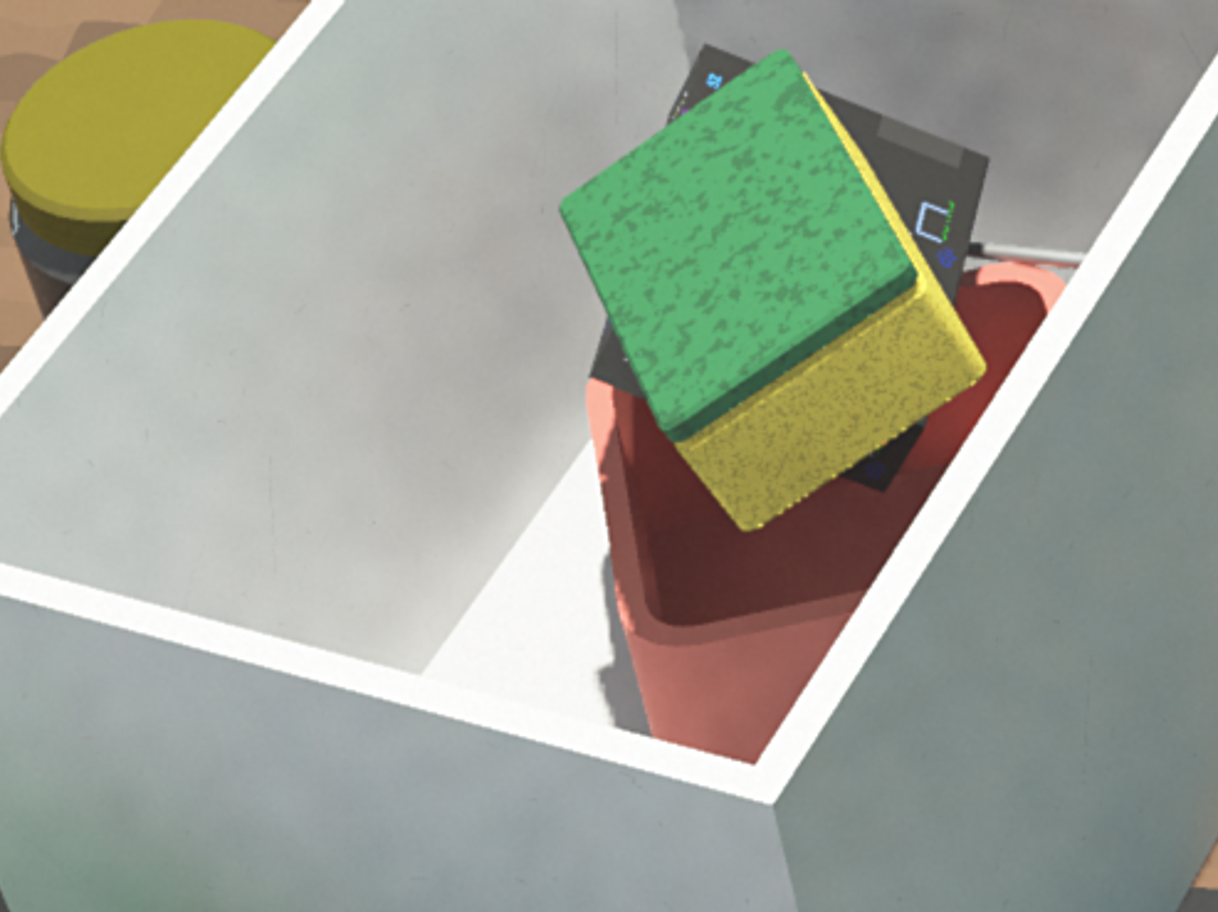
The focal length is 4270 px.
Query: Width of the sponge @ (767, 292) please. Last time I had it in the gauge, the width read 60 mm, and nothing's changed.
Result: 60 mm
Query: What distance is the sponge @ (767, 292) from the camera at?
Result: 841 mm
